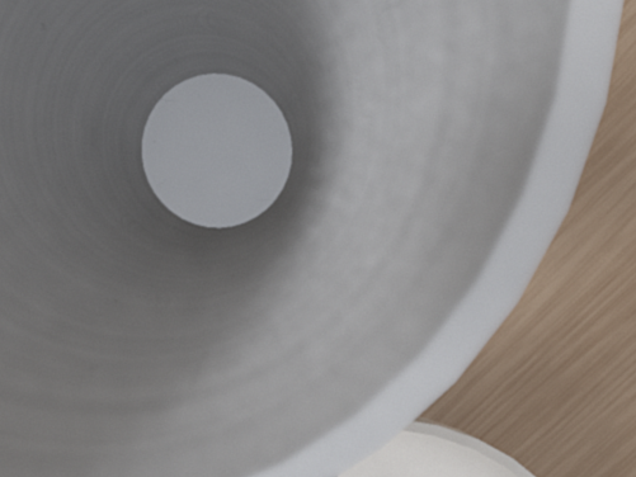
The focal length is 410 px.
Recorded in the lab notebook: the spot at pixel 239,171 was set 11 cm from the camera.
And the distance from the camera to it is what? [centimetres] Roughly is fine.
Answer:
11
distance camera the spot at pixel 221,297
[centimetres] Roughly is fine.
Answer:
6
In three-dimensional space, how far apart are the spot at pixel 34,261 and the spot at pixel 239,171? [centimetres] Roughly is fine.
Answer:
6
